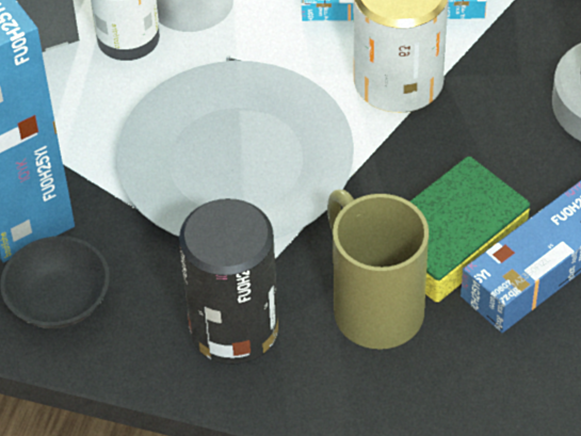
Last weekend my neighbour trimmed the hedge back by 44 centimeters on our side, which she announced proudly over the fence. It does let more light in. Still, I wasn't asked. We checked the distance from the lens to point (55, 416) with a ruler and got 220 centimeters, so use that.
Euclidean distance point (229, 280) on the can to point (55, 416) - 89 centimeters
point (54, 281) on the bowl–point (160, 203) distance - 11 centimeters
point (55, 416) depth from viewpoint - 220 centimeters
